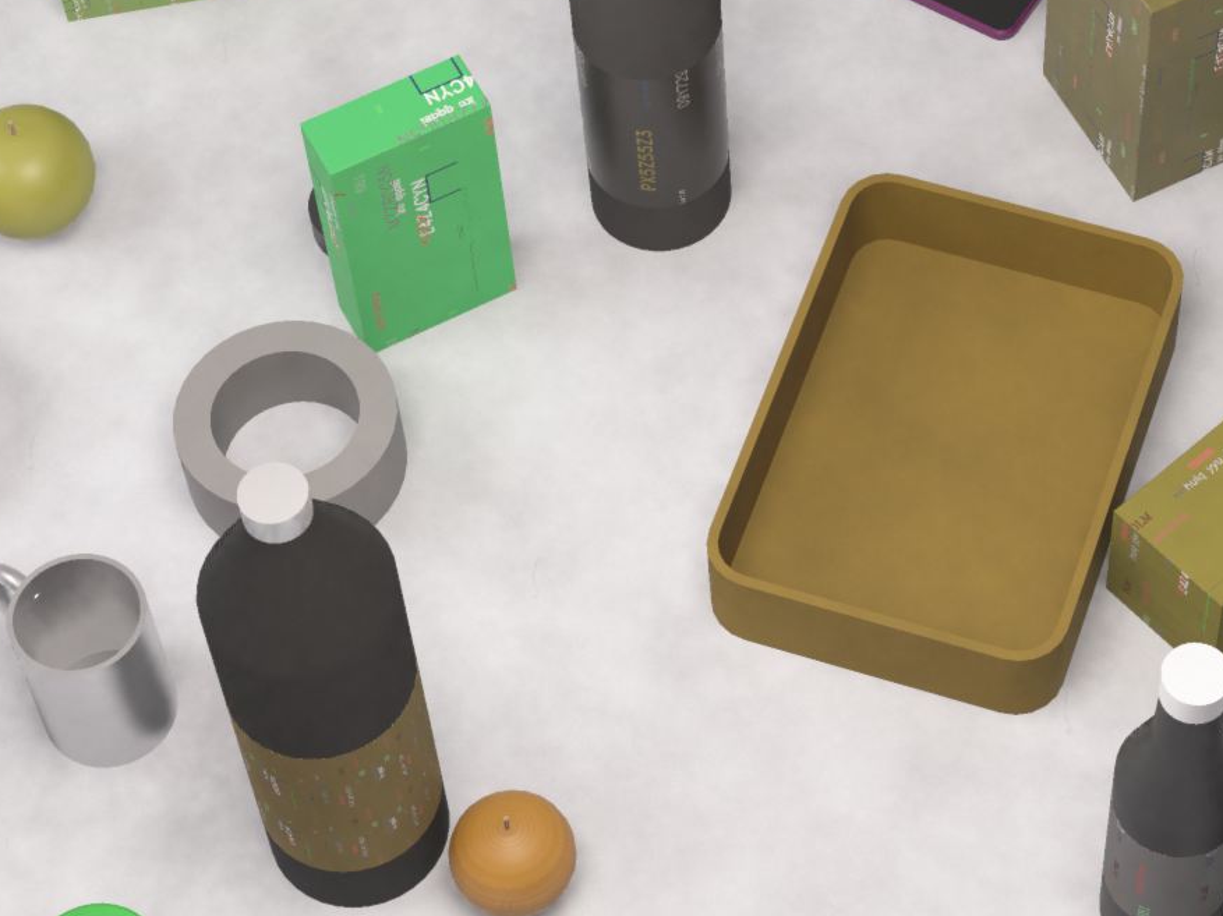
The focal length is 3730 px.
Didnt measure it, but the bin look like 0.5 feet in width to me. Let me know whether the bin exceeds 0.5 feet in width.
yes

